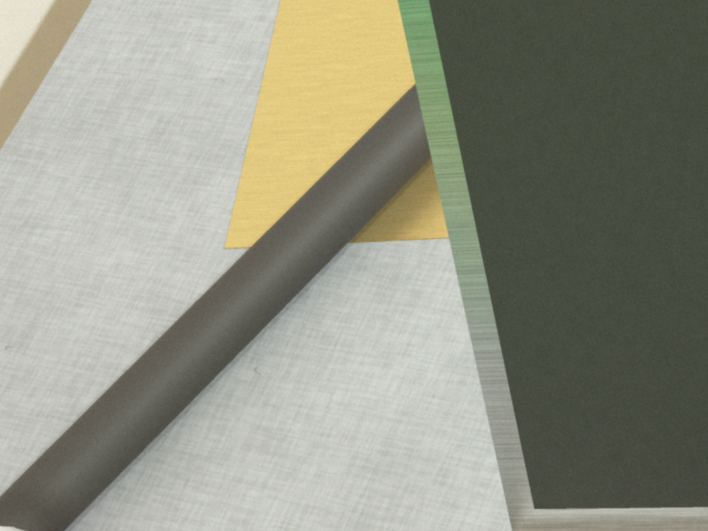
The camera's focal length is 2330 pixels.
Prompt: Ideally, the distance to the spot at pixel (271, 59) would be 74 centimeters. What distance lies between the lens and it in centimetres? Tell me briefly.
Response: Estimated at 94.9 centimeters.

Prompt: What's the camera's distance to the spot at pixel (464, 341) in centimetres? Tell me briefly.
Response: The spot at pixel (464, 341) sits about 83.2 centimeters away.

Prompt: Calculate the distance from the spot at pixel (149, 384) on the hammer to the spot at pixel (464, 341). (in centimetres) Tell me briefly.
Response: 11.3 centimeters

